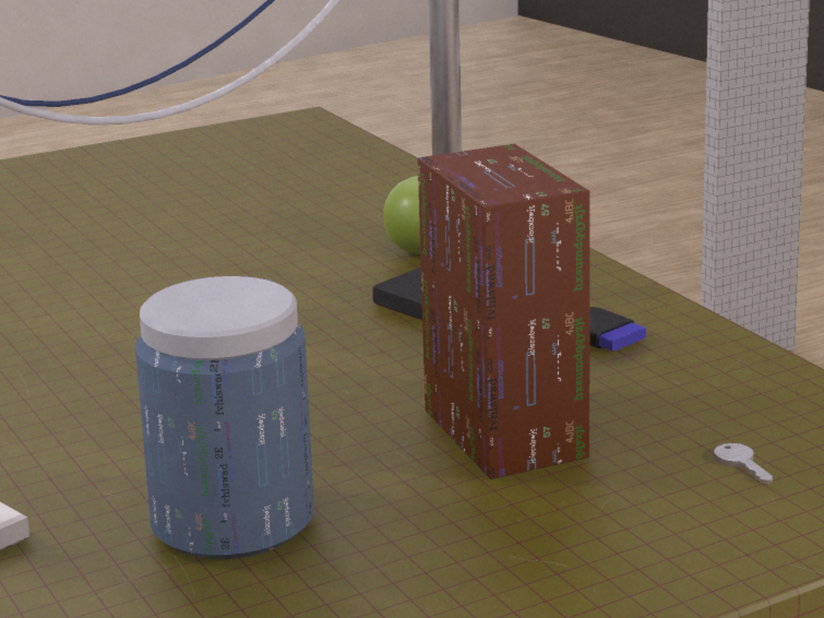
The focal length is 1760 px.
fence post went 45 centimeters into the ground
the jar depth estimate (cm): 86
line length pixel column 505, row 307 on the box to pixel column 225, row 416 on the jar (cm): 17
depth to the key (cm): 98
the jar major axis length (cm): 14
